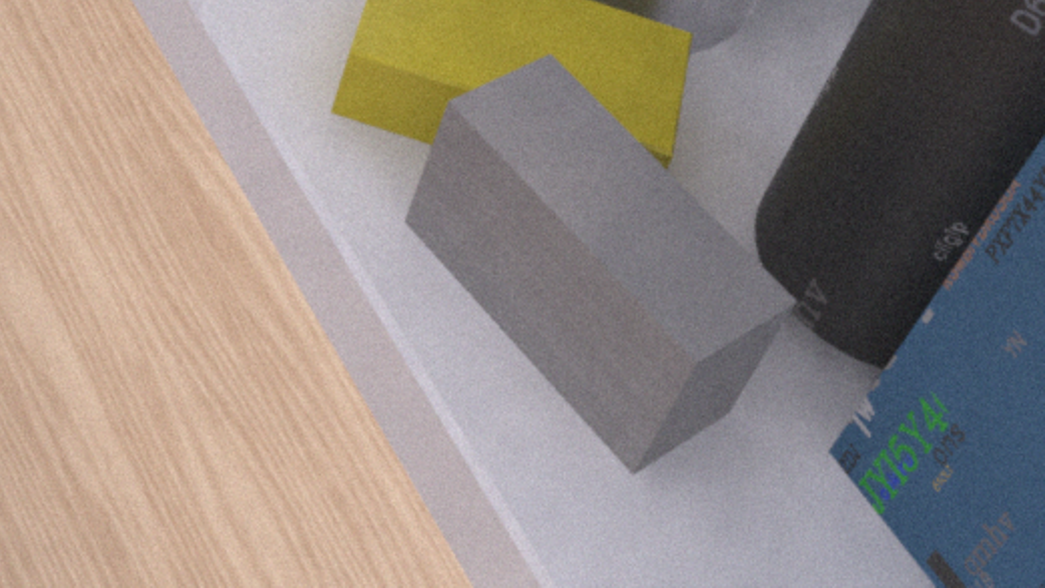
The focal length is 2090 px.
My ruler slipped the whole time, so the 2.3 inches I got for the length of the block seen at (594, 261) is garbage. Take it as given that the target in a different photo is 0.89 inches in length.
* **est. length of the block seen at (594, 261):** 3.6 inches
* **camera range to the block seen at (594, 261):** 17.4 inches
